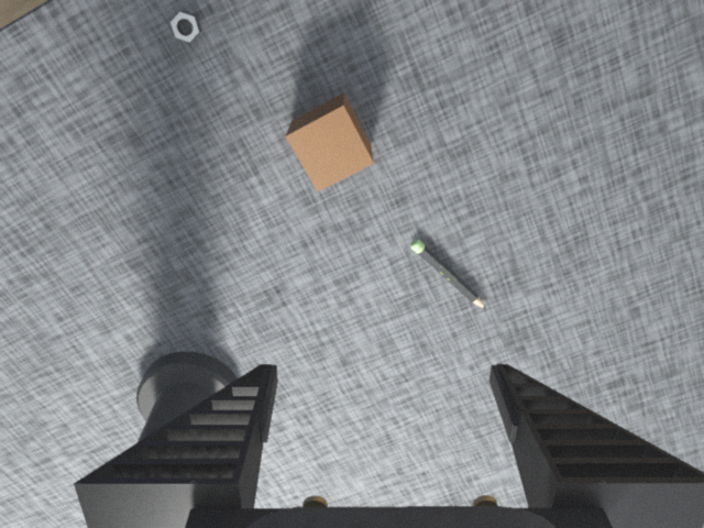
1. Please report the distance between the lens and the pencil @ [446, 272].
0.447 m
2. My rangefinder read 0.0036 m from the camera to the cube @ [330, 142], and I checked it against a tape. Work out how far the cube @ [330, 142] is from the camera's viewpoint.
0.0036 m can't be right. It looks like about 0.363 m.
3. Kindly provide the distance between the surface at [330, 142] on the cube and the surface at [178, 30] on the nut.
0.123 m
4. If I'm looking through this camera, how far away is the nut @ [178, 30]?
0.366 m
